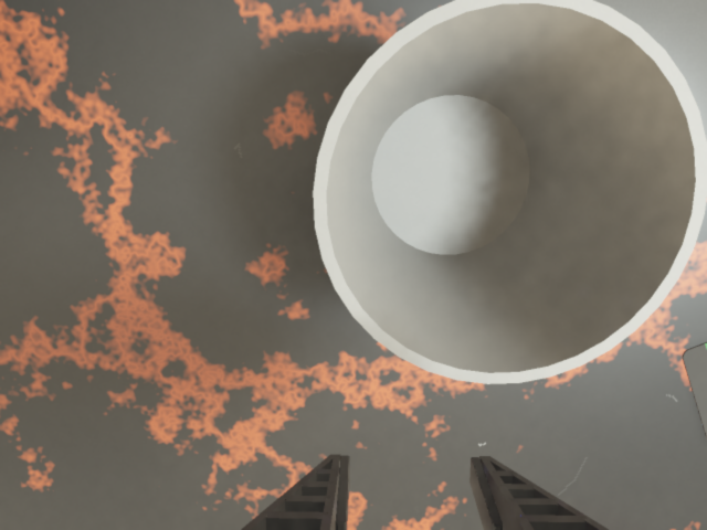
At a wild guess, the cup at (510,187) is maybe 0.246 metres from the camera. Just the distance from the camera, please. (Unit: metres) 0.195
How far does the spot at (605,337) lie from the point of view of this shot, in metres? 0.132
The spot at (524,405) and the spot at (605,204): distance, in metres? 0.102
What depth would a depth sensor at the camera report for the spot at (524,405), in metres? 0.221
